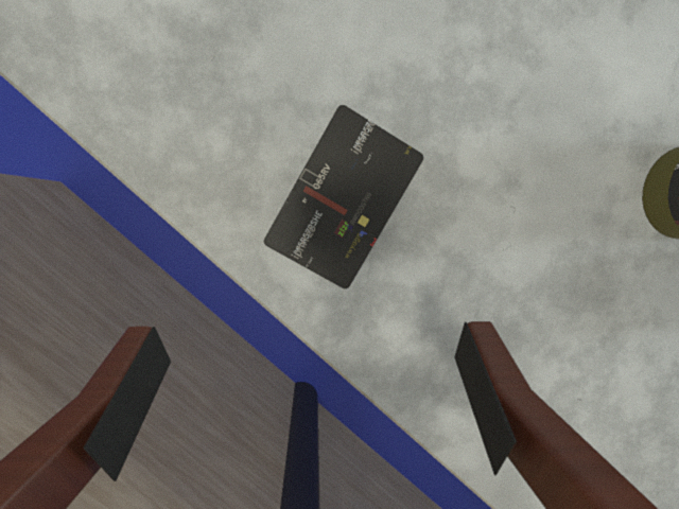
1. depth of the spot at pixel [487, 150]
7.5 in.
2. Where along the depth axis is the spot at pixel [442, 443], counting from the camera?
8.2 in.
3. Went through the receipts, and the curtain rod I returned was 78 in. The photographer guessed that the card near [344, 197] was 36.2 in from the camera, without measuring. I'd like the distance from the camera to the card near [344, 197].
7.4 in.
